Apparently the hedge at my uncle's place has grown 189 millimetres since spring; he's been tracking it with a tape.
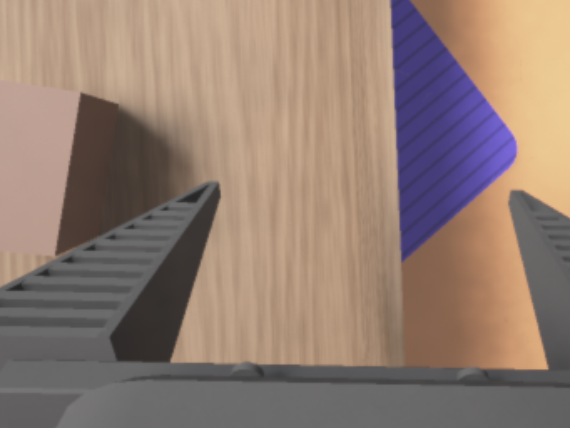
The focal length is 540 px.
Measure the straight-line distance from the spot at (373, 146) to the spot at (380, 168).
15 millimetres
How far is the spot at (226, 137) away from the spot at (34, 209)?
86 millimetres
